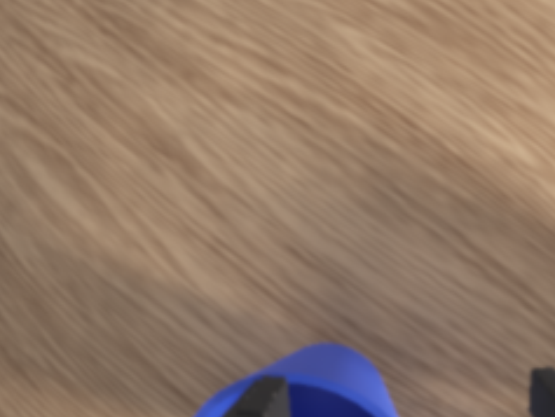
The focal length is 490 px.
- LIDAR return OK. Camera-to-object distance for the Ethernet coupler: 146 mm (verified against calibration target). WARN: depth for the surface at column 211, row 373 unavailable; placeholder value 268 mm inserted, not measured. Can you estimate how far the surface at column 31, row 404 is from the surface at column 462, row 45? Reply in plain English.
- Estimated: 312 mm.
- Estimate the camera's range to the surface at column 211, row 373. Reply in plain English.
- I'd estimate 233 mm.
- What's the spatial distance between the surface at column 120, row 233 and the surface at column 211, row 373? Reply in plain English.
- It comes to 84 mm.
